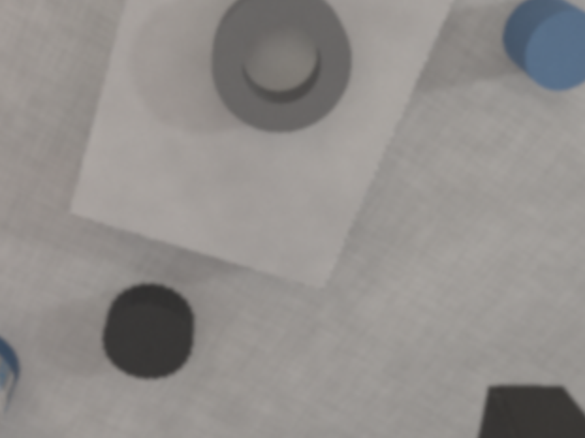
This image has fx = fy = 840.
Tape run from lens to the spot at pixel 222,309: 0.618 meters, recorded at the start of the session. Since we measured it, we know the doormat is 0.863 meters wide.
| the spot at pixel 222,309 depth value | 0.618 meters |
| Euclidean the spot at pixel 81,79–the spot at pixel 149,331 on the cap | 0.177 meters |
